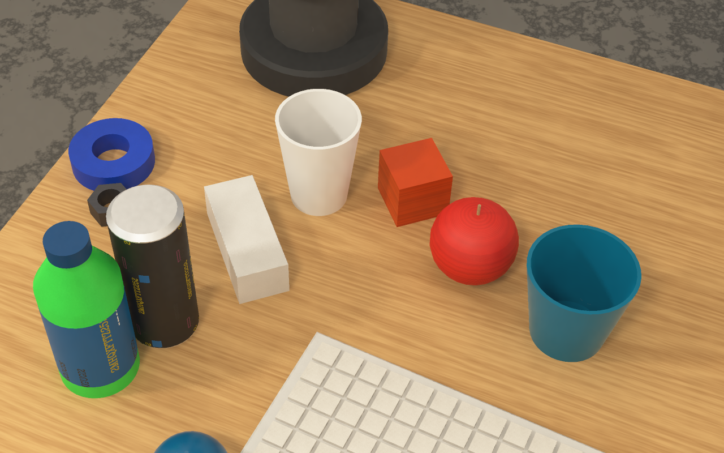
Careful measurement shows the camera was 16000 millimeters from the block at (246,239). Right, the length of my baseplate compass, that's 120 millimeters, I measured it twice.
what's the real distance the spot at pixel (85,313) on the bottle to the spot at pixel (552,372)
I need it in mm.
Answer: 349 millimeters
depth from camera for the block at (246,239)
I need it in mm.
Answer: It looks closer to 903 millimeters, so I'd double-check that 16000 millimeters.
